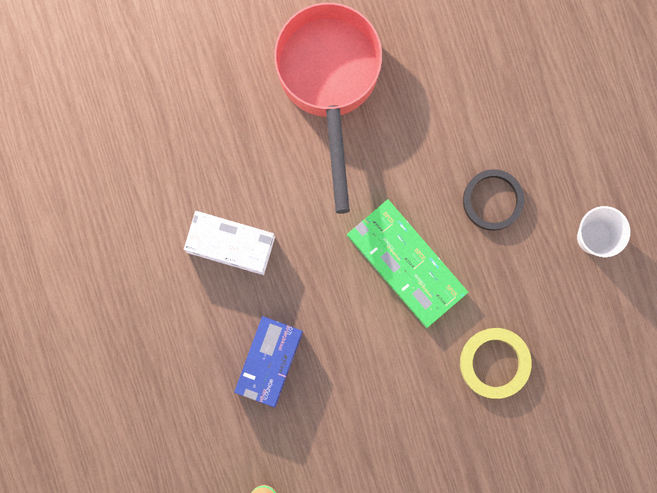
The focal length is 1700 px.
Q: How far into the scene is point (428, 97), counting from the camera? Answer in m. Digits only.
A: 2.77
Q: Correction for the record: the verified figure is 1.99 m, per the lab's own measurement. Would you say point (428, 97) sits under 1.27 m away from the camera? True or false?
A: false
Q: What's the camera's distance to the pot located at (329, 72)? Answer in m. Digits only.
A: 1.99
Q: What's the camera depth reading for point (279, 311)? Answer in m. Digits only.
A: 1.97
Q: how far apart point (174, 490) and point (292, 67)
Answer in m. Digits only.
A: 0.51
